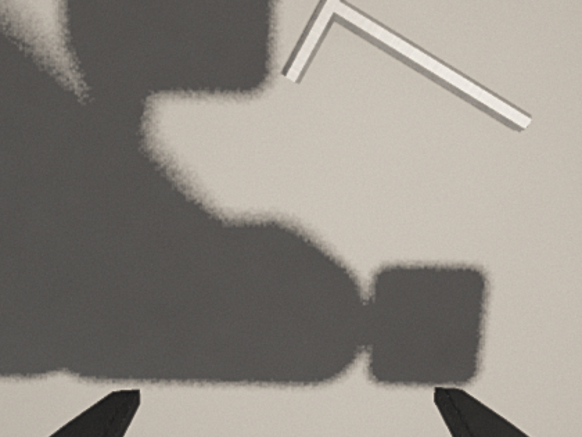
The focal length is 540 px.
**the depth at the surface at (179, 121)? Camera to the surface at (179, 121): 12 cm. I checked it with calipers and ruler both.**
12 cm.

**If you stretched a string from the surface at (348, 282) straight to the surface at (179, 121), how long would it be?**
Approximately 5.4 cm.

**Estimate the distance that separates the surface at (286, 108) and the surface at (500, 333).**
Approximately 7.4 cm.

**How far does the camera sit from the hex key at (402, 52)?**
Approximately 11.1 cm.

